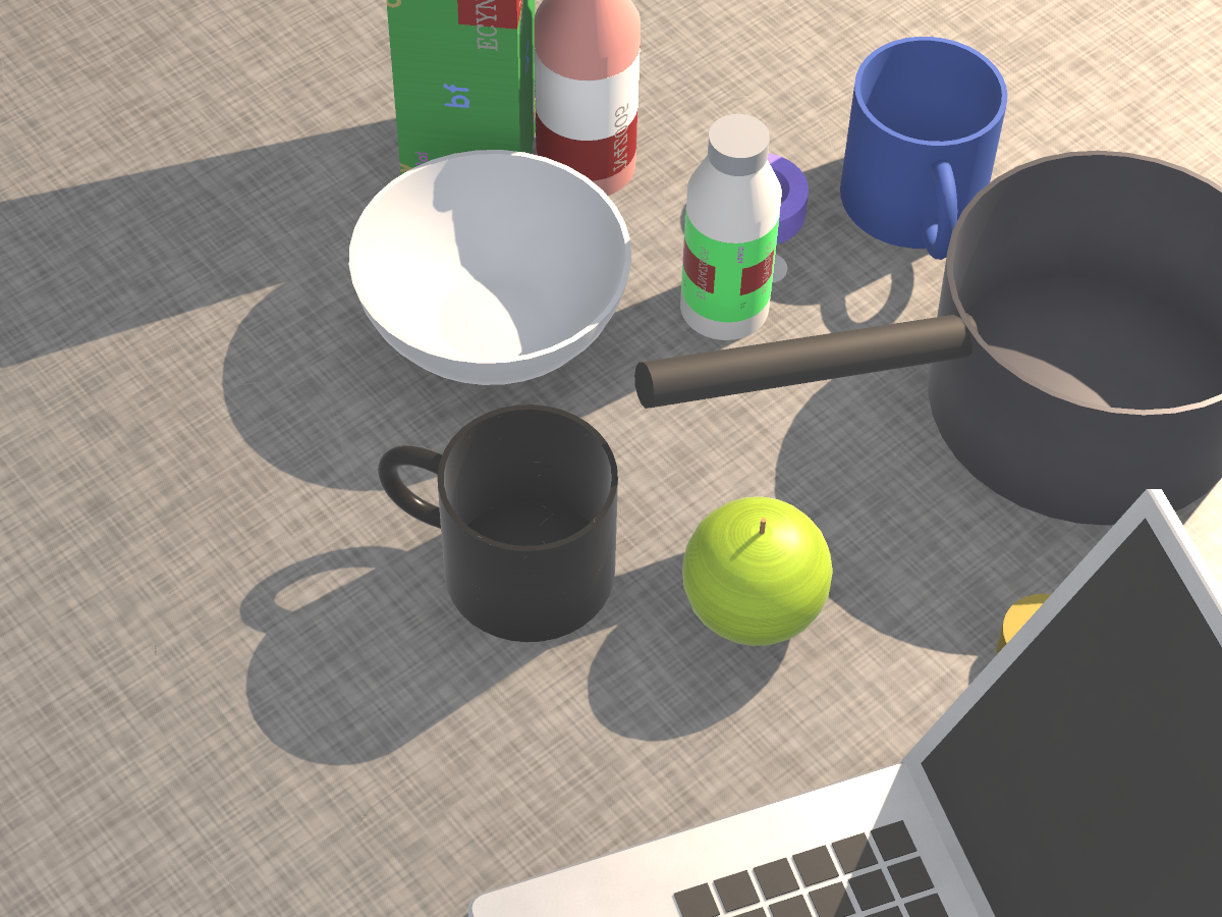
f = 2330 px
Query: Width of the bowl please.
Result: approx. 144 millimeters
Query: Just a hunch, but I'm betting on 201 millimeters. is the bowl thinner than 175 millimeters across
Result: yes
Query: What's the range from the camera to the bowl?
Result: approx. 1258 millimeters
